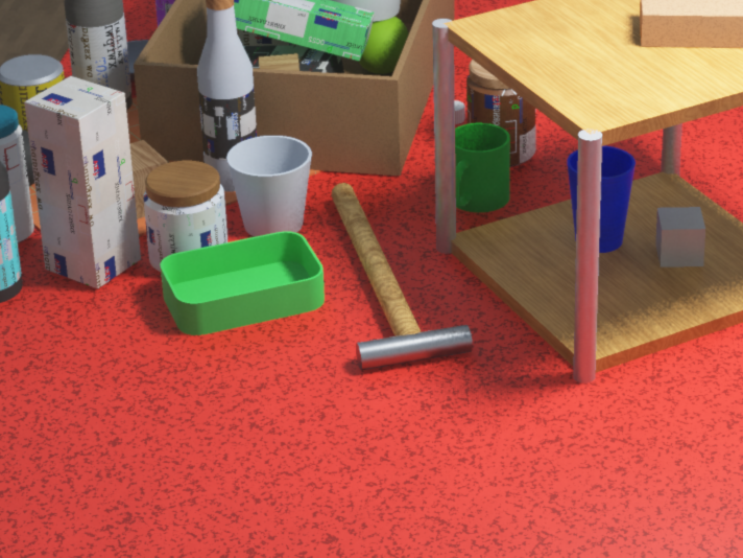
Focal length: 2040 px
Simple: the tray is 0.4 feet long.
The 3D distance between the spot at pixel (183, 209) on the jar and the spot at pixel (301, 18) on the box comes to 0.9 feet.
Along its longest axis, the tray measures 0.4 feet.
